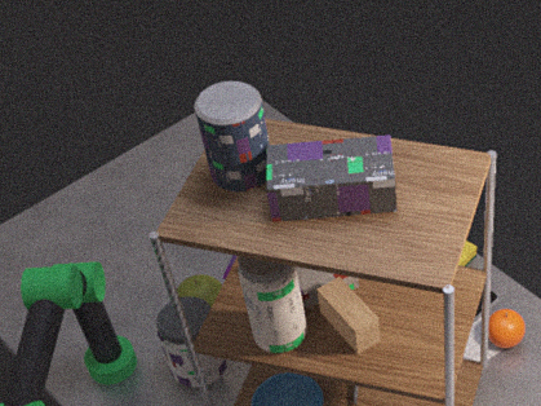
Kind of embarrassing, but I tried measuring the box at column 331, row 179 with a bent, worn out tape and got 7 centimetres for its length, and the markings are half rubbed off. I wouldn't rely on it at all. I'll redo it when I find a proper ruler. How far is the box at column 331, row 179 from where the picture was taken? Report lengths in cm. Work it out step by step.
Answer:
True span: about 14.2 cm
Endpoints: (266, 184), (394, 173)
Span in the image = sqrt((394 - 266)^2 + (184 - 173)^2) = 128 px
Focal length: about 1010 px
Depth = focal length * true span / span in the image = 1010 * 14.2 / 128 = 112.0 cm
